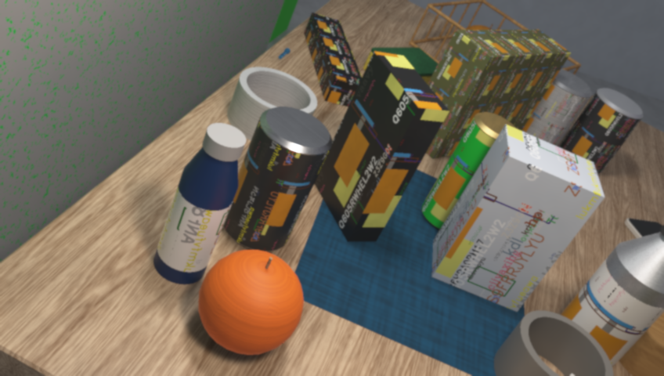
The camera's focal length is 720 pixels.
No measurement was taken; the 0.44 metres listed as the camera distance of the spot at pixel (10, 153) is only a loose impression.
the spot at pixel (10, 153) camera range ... 0.743 metres
